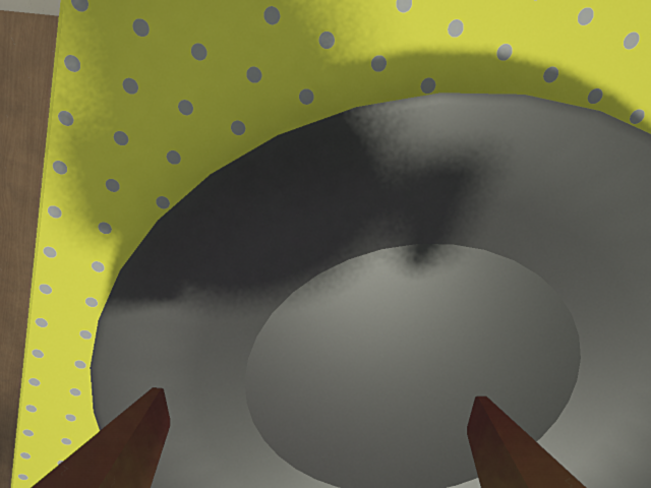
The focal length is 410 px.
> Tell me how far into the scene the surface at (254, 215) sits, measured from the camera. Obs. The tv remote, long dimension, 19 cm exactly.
I'd say 12.4 cm.
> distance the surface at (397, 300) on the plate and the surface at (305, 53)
About 9.2 cm.
